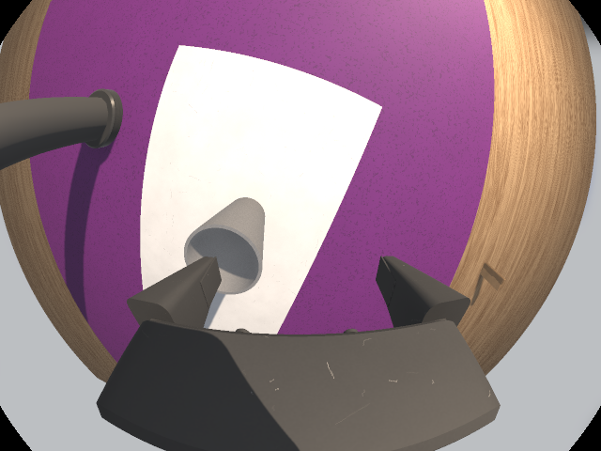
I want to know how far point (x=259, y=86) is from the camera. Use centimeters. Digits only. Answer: 21.3
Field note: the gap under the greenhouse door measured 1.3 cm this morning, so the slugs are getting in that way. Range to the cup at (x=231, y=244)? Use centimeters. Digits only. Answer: 25
